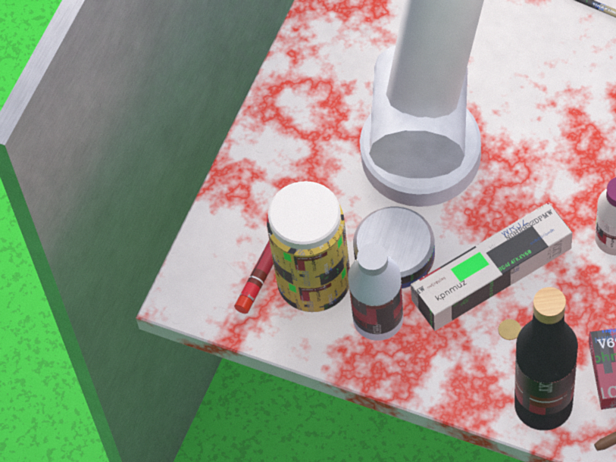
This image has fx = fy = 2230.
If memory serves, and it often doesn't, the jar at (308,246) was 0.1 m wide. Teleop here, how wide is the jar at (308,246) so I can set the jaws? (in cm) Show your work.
Depth ≈ 222.2 cm
Edges: (271, 253), (346, 240)
Size in the image = √((346 - 271)² + (253 - 240)²) = 76 px
True size = depth × size in the image / focal length = 222.2 × 76 / 2230 = 7.6 cm
